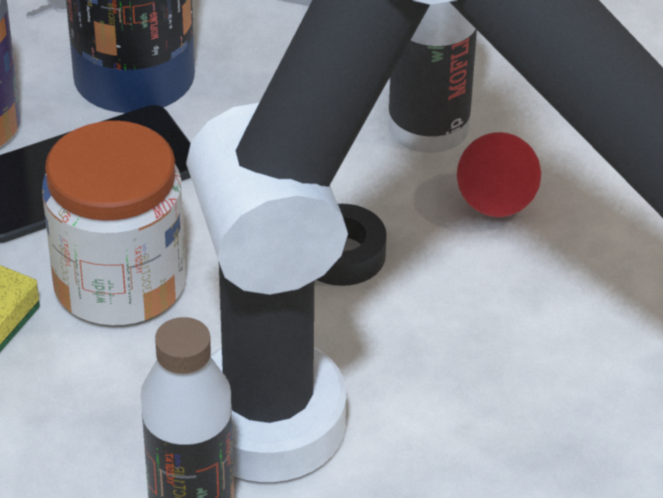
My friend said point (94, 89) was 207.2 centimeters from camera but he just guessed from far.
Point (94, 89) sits 150.8 centimeters from the camera.
